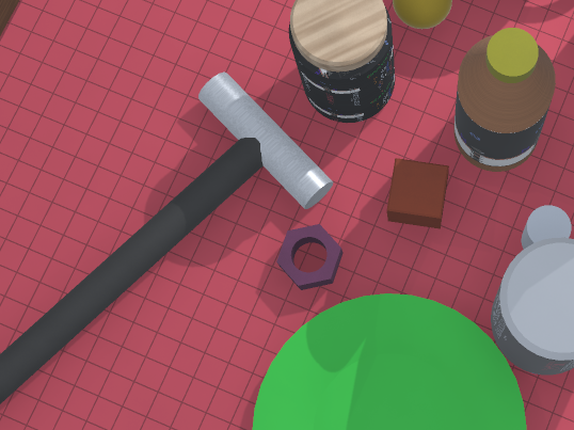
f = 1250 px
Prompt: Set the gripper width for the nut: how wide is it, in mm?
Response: I'd say 46 mm.

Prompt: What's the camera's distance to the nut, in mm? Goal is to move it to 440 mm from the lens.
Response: Close to 845 mm.

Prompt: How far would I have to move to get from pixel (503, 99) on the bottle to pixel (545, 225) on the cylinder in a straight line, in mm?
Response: Estimated: 111 mm.

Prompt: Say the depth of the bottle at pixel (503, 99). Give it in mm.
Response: Looks like 749 mm.

